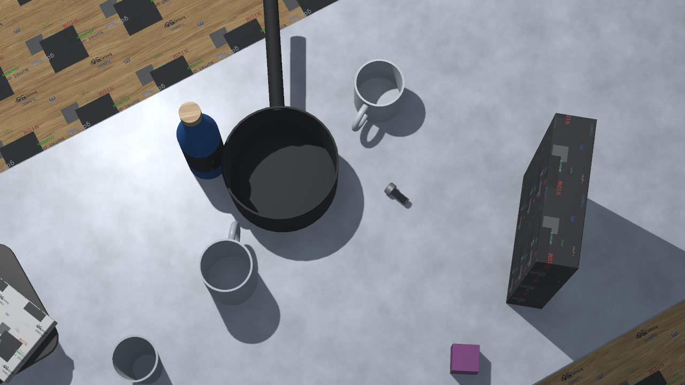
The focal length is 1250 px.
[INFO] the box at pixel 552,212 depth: 1.57 m
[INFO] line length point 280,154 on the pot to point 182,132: 0.21 m
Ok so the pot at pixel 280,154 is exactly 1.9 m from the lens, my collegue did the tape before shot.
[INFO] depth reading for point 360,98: 1.85 m
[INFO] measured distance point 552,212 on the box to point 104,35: 1.34 m
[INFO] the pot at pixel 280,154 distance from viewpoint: 1.9 m
